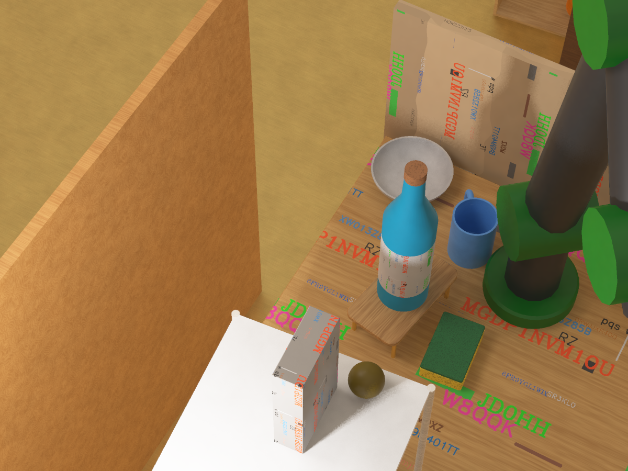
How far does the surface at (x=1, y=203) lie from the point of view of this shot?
3.11 meters
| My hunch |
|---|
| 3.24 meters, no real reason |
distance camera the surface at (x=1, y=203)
3.11 meters
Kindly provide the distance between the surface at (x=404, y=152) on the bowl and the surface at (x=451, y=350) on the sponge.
0.38 meters
